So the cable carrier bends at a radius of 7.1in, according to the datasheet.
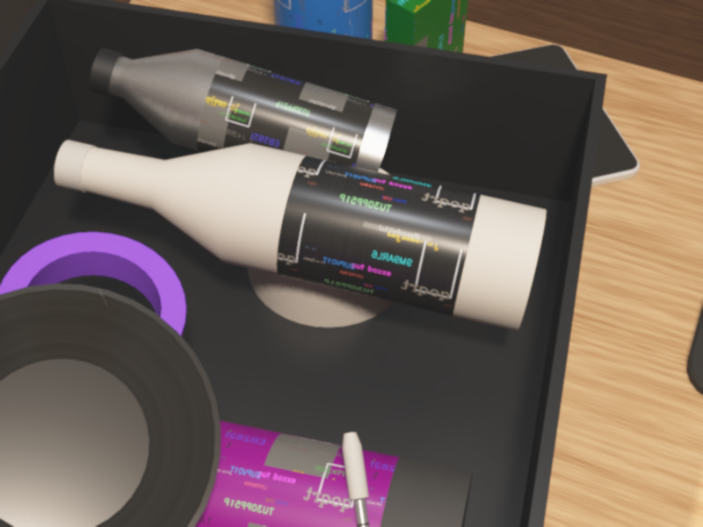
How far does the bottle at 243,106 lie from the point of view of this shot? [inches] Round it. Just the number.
29
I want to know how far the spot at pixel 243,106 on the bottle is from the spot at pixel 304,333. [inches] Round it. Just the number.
6
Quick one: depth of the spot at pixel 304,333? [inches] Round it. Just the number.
30
